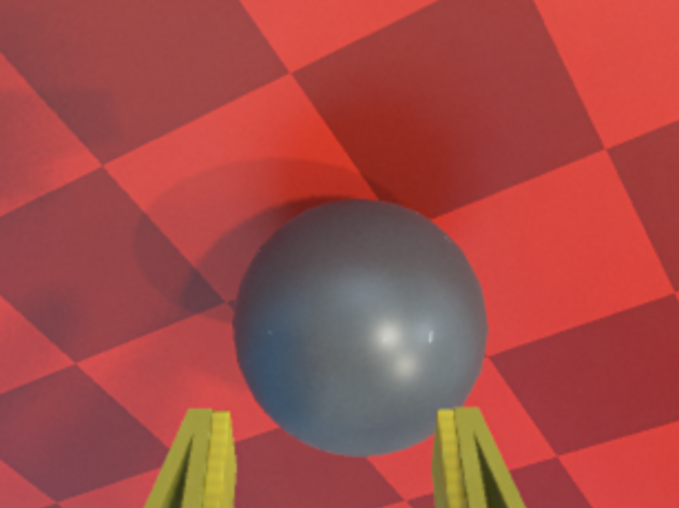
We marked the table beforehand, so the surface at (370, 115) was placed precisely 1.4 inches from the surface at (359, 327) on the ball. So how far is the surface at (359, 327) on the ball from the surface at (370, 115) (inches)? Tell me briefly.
I get 1.4 inches.
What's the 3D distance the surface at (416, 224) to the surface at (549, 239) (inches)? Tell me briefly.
1.3 inches
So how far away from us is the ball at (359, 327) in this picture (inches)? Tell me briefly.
The camera is 4.8 inches from the ball at (359, 327).
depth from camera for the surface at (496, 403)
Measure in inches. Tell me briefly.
The depth is 7.3 inches.
